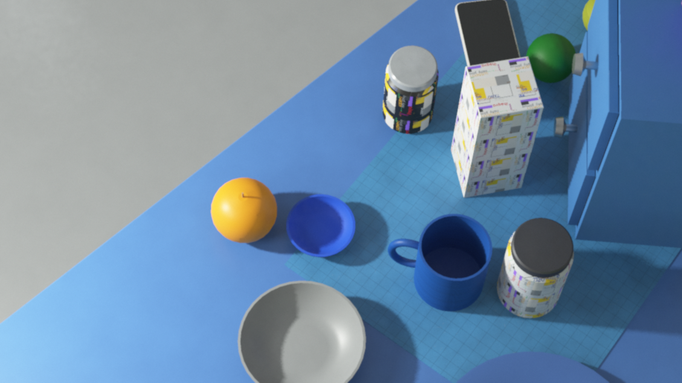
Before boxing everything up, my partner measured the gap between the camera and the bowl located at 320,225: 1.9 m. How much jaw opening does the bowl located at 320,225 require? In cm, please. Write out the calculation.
Depth ≈ 190.0 cm (your figure)
Edges: (286, 225), (354, 225)
Span in the image = 354 − 286 = 68 px
Focal length ≈ 1470 px
Real span = depth × span in the image / focal length = 190.0 × 68 / 1470 = 8.8 cm
